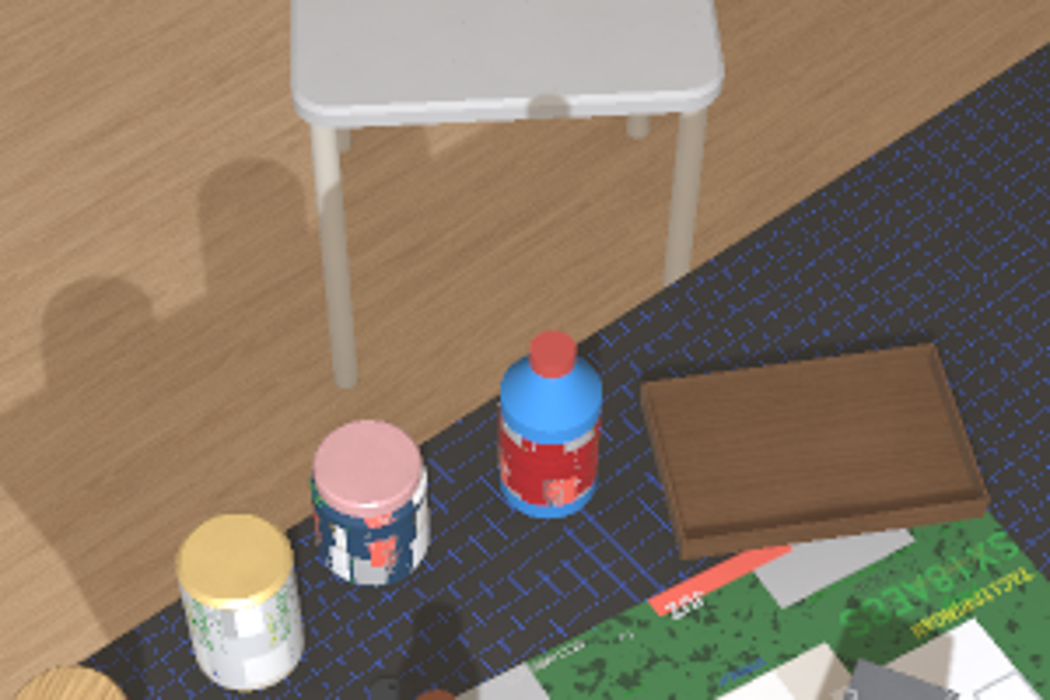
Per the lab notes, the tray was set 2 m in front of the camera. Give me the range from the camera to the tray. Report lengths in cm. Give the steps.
Distance = 200.0 cm (your figure)
No estimate is needed, so the answer is 200.0 cm.
